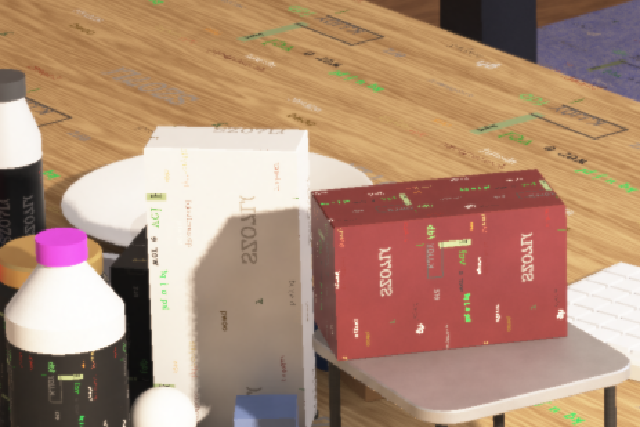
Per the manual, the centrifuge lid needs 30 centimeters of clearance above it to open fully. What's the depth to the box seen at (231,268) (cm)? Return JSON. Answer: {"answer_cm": 253}
